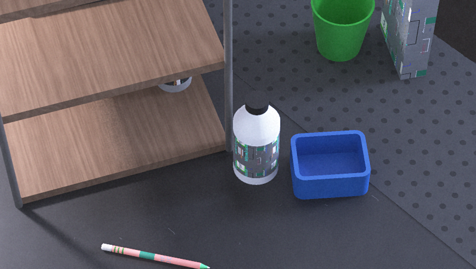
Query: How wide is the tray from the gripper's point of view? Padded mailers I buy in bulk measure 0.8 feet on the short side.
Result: approx. 0.3 feet
